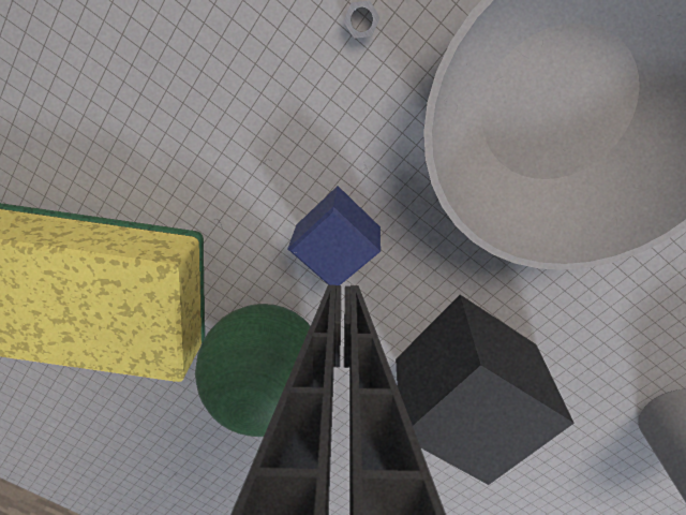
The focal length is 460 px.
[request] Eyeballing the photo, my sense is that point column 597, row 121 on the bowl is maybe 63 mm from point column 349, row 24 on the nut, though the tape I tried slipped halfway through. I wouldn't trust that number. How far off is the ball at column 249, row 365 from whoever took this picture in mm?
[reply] 209 mm
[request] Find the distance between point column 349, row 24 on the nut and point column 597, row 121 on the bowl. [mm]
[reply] 114 mm
